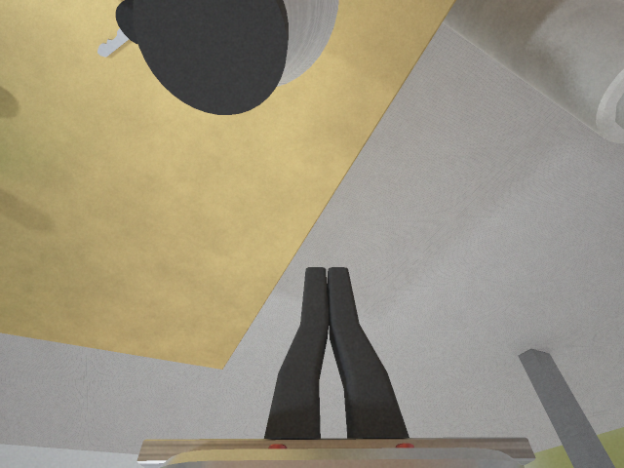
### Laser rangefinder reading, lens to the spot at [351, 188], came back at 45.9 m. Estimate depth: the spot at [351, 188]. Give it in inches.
Roughly 45.9 inches. The 45.9 m figure must have the wrong number or unit.

